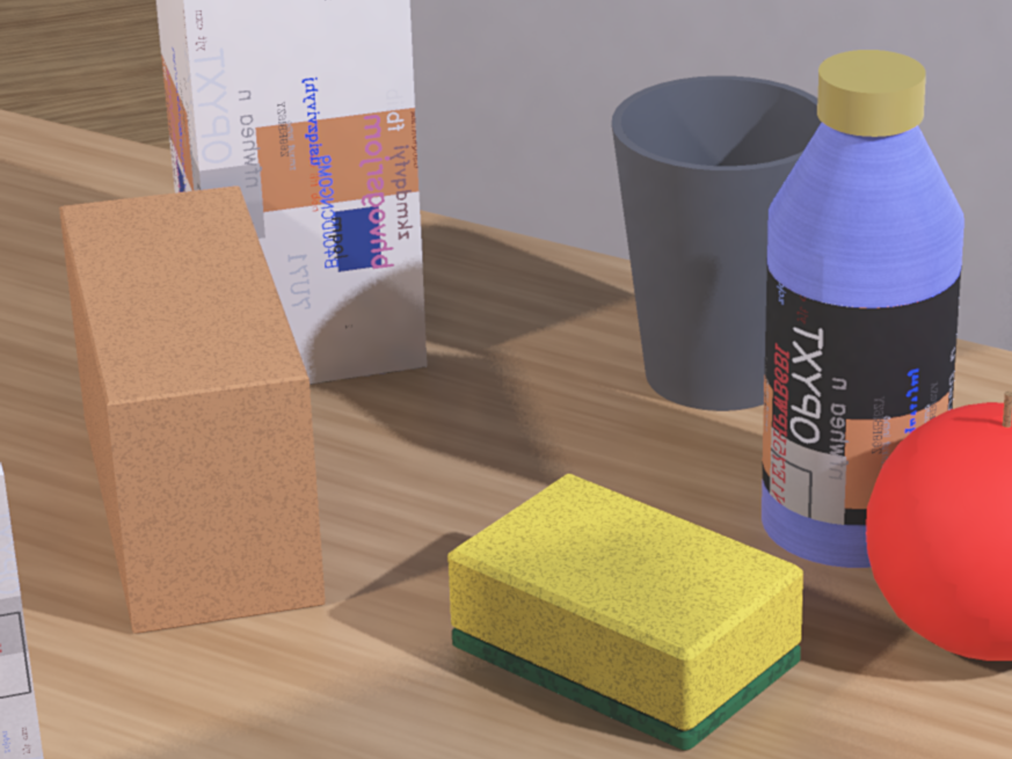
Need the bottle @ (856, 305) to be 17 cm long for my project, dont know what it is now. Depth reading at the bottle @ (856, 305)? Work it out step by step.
True span ≈ 15.4 cm
Endpoints: (849, 567), (874, 50)
Apparent span = √((874 - 849)² + (567 - 50)²) = 518 px
Focal length ≈ 2940 px
Depth = focal length × true span / apparent span = 2940 × 15.4 / 518 = 87.4 cm
